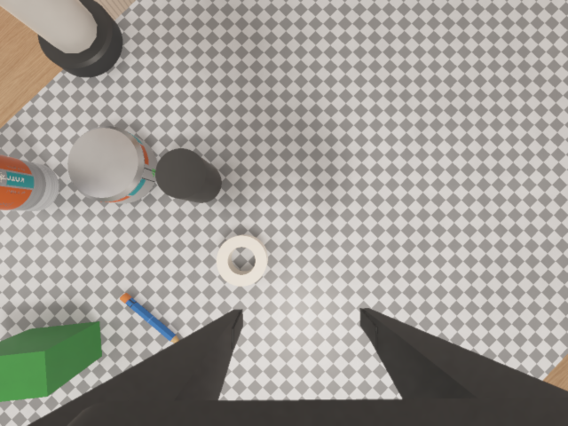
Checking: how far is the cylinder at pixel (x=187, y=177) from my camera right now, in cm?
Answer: 21.8cm
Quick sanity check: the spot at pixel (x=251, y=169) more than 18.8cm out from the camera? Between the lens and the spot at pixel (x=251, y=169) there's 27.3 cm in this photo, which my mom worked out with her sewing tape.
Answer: Yes
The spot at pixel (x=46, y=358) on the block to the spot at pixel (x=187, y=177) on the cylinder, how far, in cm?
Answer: 21.6cm
